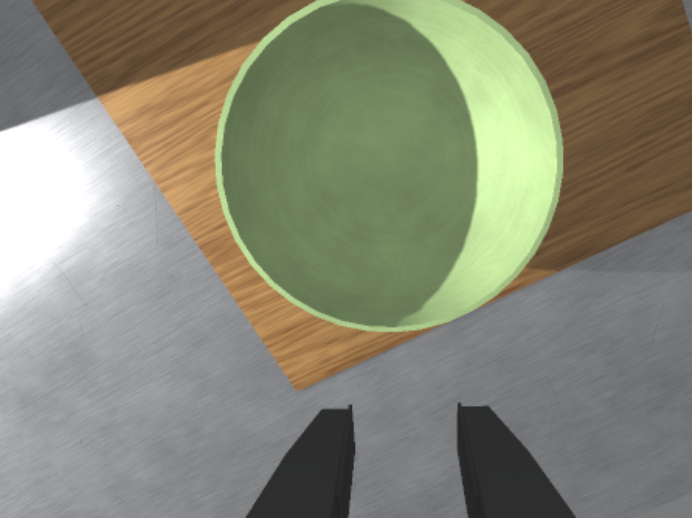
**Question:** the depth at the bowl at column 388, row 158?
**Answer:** 27.4 cm

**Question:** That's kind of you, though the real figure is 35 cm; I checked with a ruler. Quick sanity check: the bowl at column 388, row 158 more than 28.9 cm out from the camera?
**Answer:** yep

